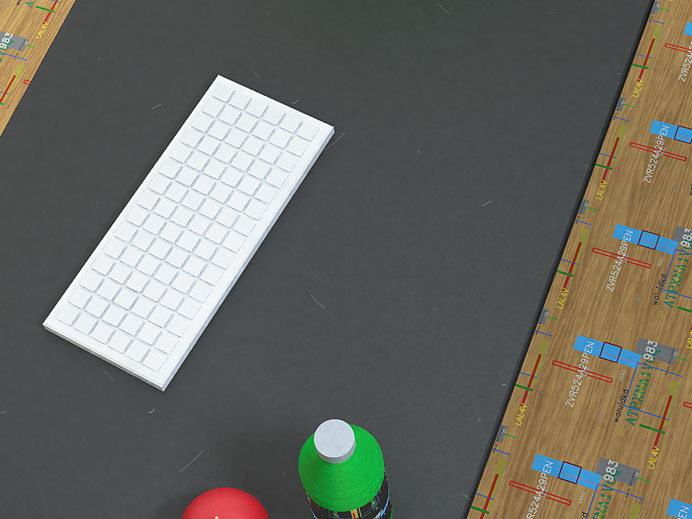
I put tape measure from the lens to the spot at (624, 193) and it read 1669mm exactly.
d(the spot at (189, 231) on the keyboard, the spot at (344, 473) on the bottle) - 267mm
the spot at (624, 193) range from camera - 1669mm
